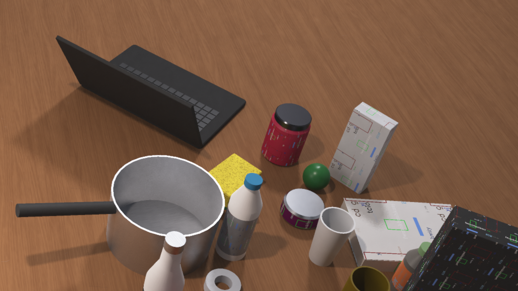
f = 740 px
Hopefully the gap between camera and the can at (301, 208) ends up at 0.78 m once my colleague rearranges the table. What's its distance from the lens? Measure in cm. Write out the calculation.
Actual size ~ 7.7 cm
Edges: (283, 199), (319, 216)
Size in the image = sqrt((319 - 283)**2 + (216 - 199)**2) = 40 px
Depth = focal length * actual size / size in the image = 740 * 7.7 / 40 = 142.4 cm
